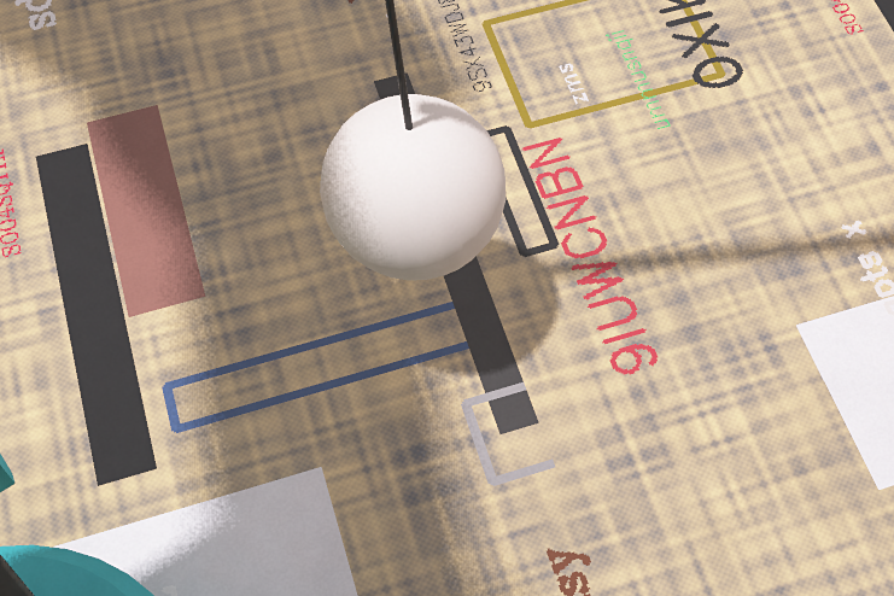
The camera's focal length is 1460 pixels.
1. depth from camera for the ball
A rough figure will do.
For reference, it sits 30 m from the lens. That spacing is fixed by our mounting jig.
I think there's been a mix-up: it looks like 30 centimetres, not 30 m.
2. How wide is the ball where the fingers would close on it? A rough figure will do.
about 4 centimetres
